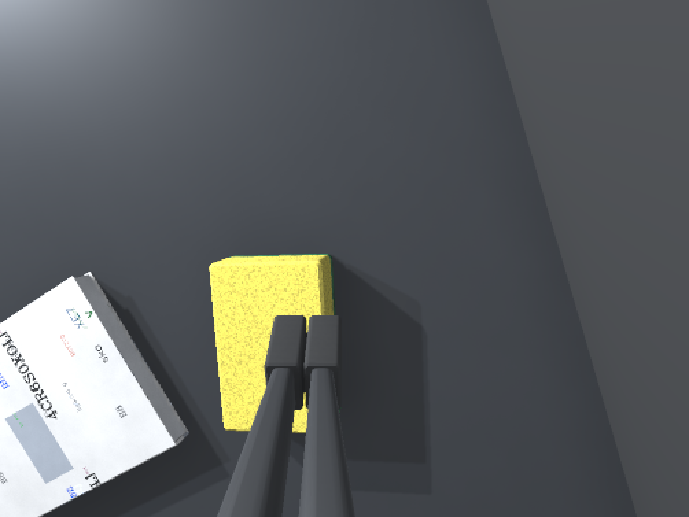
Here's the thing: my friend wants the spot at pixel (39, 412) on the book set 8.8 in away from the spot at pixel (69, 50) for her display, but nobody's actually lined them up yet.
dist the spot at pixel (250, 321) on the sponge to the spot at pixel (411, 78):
7.2 in
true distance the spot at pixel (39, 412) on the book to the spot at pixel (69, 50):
10.4 in
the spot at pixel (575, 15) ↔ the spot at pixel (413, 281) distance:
8 in
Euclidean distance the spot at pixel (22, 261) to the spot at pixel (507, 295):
14 in
